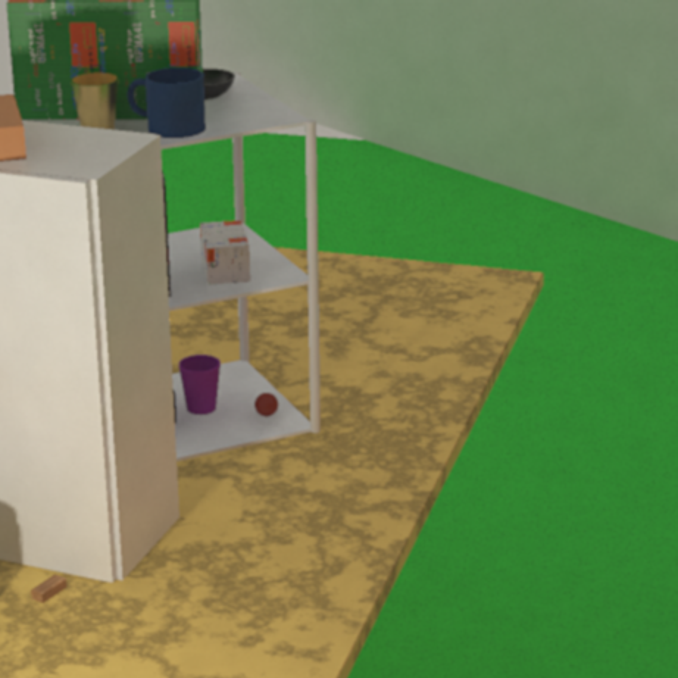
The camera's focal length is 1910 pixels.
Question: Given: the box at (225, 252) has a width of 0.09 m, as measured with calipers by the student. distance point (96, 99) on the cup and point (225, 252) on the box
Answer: 0.4 m

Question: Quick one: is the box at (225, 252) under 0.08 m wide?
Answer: no

